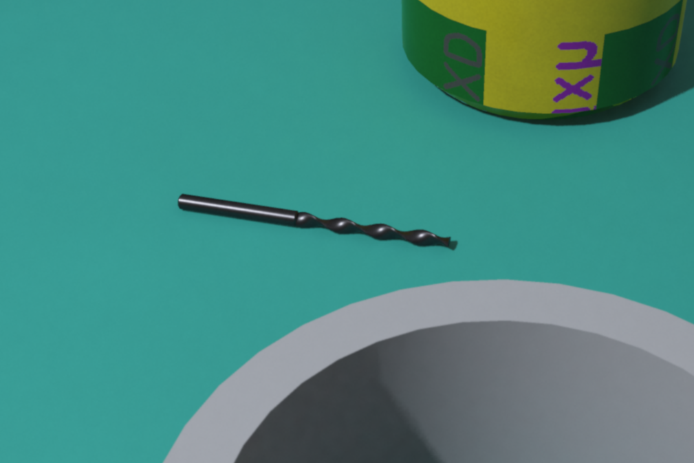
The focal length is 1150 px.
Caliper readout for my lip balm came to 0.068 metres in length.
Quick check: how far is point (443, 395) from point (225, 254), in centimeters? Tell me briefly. Approximately 9.1cm.
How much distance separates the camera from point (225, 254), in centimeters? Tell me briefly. That's 25.8cm.
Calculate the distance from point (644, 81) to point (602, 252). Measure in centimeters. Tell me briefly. 5.8cm or so.
